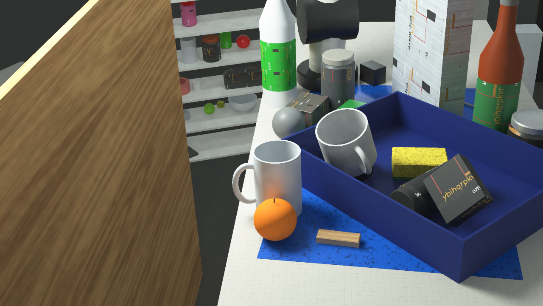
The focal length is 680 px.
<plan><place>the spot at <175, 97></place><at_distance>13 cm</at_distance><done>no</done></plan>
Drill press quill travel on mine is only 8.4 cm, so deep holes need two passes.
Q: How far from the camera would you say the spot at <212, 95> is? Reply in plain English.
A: The z-distance from the camera to the spot at <212, 95> is 308.7 cm.
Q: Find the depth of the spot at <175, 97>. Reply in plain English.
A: Seen from the camera, the spot at <175, 97> lies at a depth of 206.1 cm.
